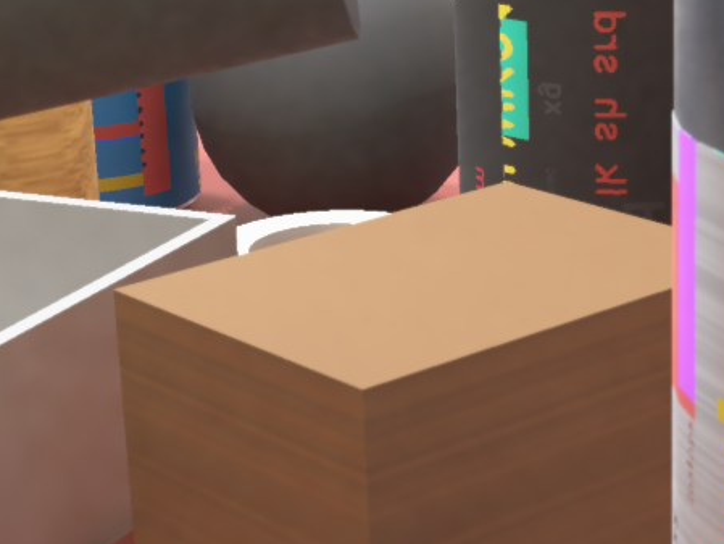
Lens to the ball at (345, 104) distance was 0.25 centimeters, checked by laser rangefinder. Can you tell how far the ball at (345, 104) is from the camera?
I think there's been a mix-up: it looks like 48 centimeters, not 0.25 centimeters.
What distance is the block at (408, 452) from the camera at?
28 centimeters
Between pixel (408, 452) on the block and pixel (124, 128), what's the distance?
25 centimeters
